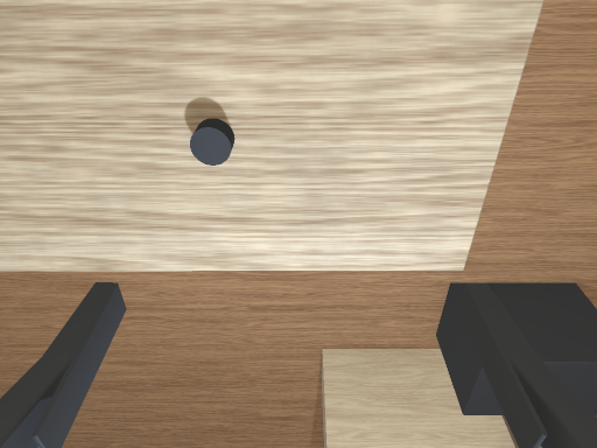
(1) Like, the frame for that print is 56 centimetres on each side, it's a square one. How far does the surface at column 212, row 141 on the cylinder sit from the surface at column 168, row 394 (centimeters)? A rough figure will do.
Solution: About 195 centimetres.
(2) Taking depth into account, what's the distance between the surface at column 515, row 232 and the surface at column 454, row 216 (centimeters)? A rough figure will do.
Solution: About 110 centimetres apart.
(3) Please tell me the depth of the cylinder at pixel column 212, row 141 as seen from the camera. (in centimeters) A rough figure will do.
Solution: Its depth is about 40 centimetres.
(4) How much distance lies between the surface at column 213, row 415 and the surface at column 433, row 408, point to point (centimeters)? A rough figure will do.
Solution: 117 centimetres
